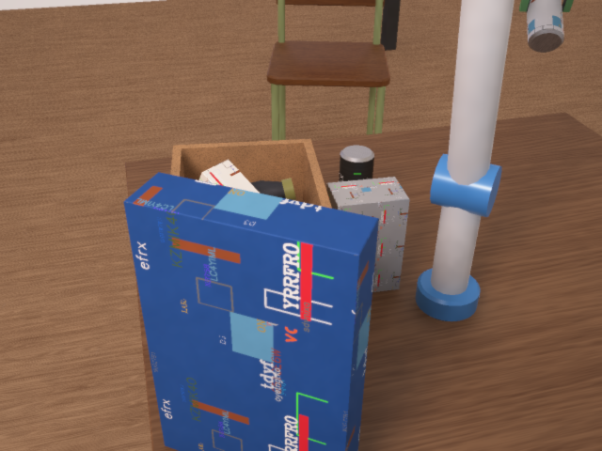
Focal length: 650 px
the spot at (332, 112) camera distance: 315.7 centimetres.
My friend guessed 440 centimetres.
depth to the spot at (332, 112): 315.7 centimetres.
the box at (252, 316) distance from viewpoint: 54.6 centimetres.
